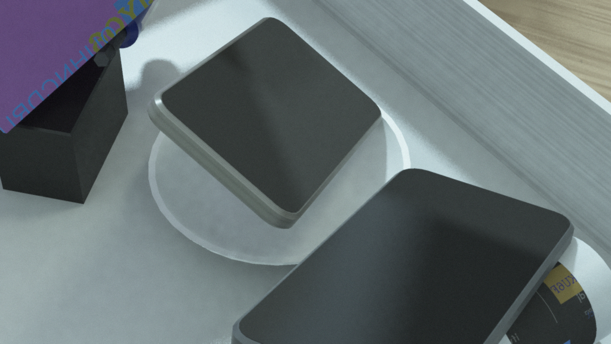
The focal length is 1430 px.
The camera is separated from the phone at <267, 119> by 55.7 centimetres.
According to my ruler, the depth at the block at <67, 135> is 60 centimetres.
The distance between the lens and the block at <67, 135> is 60 centimetres.
